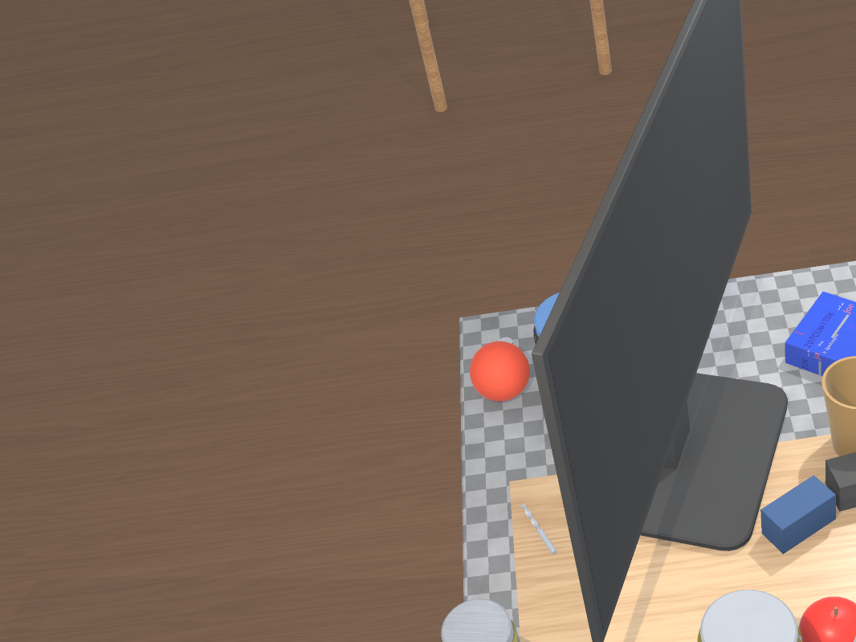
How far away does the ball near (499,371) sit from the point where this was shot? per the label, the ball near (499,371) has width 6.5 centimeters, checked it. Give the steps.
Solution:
Actual size = 6.5 cm (from the question)
Opposite edges: (478, 392), (520, 350)
Apparent size = sqrt((520 - 478)^2 + (392 - 350)^2) = 59 px
Focal length ≈ 1350 px
Depth = focal length * actual size / apparent size = 1350 * 6.5 / 59 = 148.7 cm
